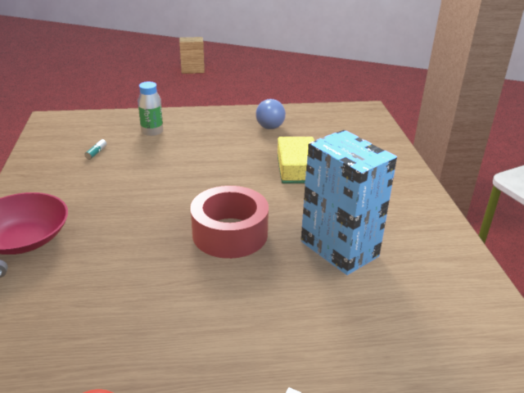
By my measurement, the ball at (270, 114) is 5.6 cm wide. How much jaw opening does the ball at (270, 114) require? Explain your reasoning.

True span = 5.6 cm (your figure)
Answer: 5.6 cm
